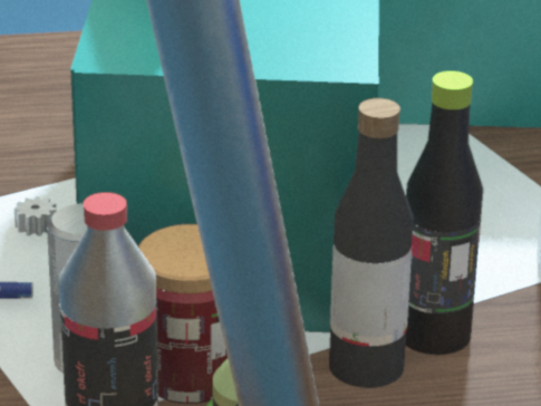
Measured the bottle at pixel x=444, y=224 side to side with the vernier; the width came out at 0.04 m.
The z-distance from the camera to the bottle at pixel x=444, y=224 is 1.12 m.
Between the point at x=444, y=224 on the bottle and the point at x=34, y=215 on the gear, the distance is 0.3 m.
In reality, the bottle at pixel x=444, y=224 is 0.04 m wide.
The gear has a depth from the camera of 1.27 m.
